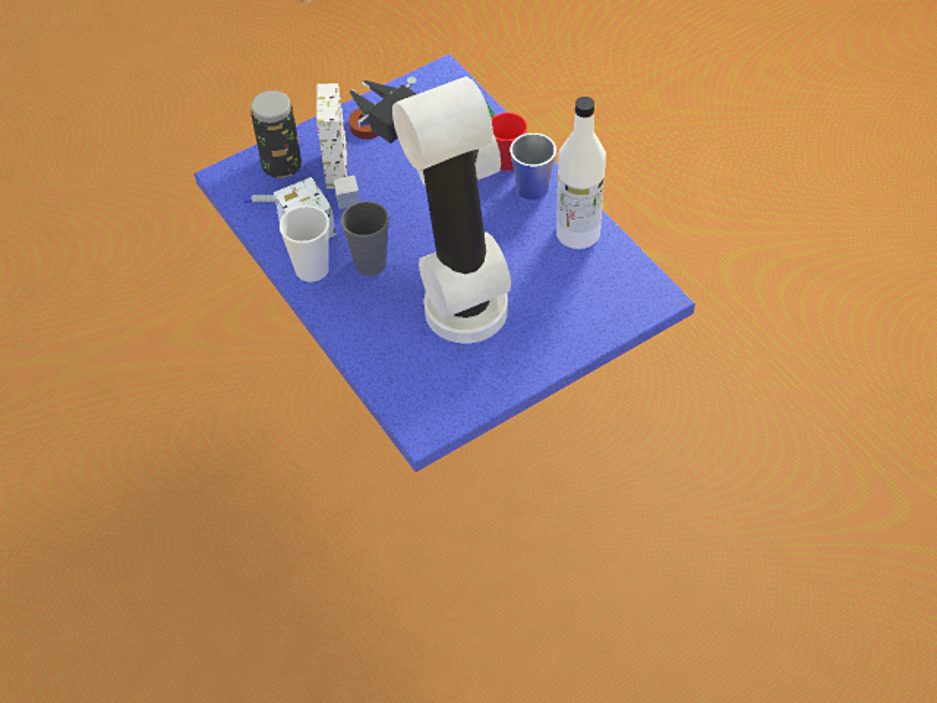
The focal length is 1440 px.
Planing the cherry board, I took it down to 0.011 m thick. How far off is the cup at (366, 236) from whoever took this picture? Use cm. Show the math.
Real span ~ 12.3 cm
Endpoints: (365, 201), (365, 274)
Span in the image = 274 - 201 = 73 px
Depth = focal length * real span / span in the image = 1440 * 12.3 / 73 = 242.6 cm
